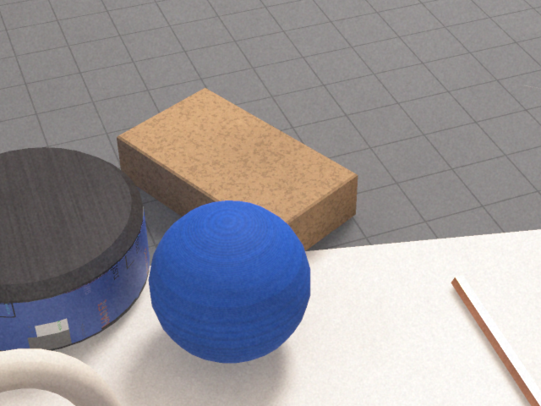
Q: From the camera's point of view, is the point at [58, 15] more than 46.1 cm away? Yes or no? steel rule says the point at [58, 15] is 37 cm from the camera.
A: no
